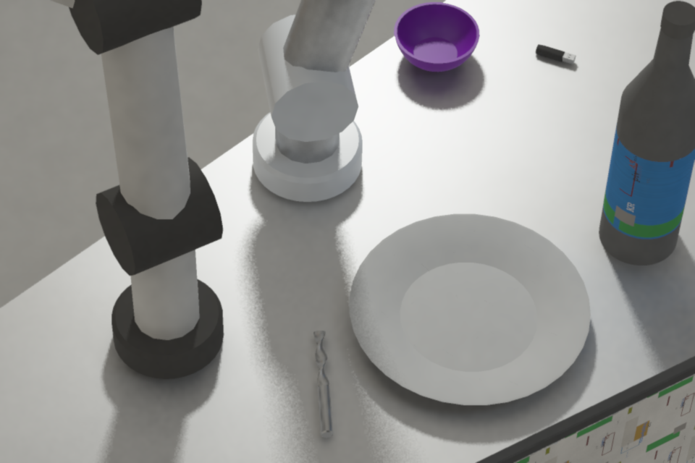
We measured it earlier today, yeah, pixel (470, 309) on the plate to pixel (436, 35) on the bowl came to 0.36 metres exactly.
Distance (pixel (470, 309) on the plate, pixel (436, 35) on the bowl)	0.36 metres.
